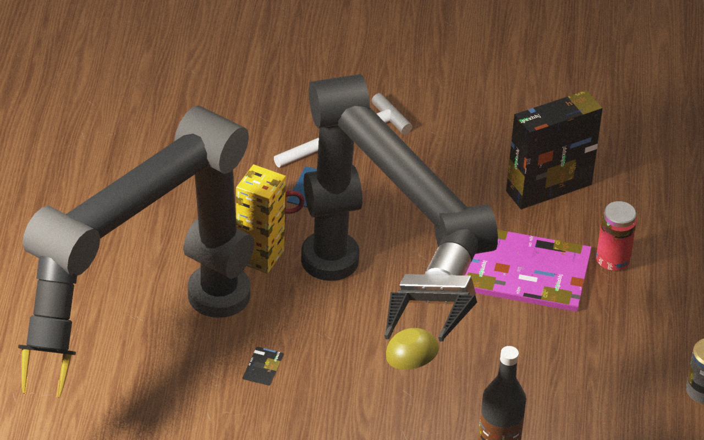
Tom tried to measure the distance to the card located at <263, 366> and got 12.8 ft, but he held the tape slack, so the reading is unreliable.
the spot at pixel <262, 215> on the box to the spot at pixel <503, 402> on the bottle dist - 2.2 ft
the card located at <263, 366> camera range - 15.1 ft
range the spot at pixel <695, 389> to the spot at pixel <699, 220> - 1.6 ft
